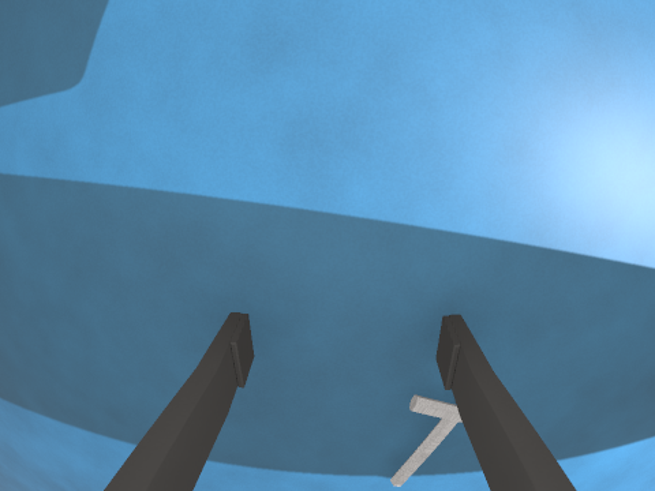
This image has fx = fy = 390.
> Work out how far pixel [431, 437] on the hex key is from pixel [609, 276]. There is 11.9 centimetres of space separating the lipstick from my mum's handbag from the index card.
9.2 centimetres
